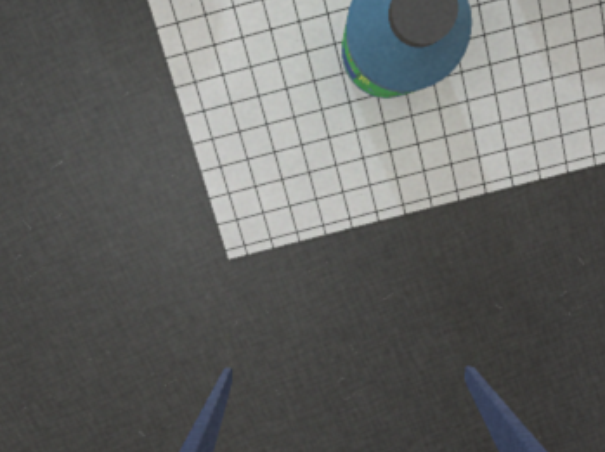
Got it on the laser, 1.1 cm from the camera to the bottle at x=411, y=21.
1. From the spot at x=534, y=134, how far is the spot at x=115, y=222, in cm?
32.5 cm
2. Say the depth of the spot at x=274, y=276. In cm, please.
43.6 cm
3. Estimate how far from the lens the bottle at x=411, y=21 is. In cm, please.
It looks closer to 24.8 cm, so I'd double-check that 1.1 cm.
